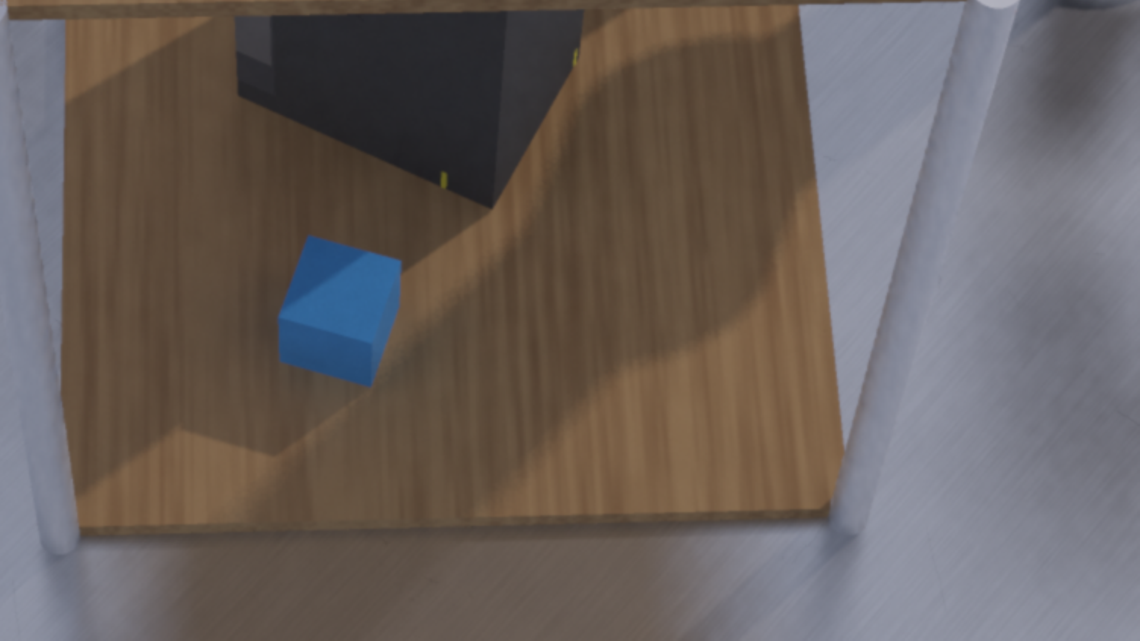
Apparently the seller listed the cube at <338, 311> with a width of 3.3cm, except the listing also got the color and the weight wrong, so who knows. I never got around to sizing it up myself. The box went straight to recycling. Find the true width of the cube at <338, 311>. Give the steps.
Distance from the camera ≈ 116.2 cm
Endpoints: (286, 295), (391, 325)
Apparent size = √((391 − 286)² + (325 − 295)²) = 109 px
Focal length ≈ 3800 px
Actual size = distance from the camera × apparent size / focal length = 116.2 × 109 / 3800 = 3.3 cm
